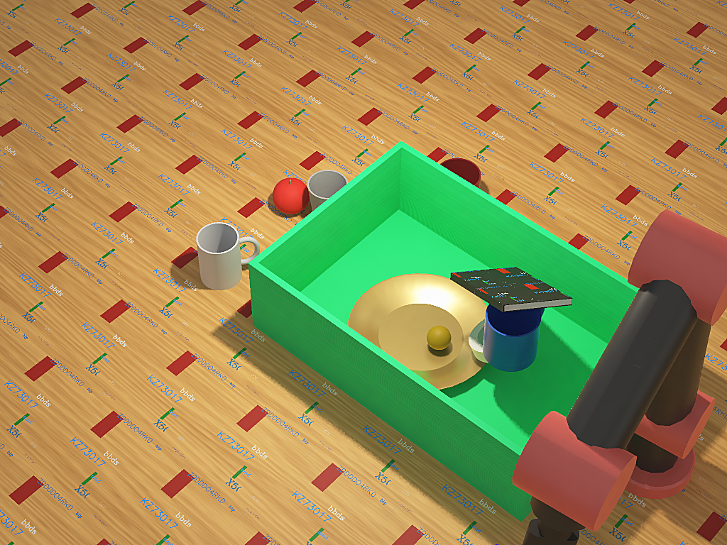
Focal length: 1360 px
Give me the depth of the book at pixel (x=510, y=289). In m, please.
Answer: 2.23
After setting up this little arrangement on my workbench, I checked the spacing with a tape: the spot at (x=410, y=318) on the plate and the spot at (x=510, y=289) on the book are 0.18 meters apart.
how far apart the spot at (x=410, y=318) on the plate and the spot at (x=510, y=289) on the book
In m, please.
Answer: 0.18
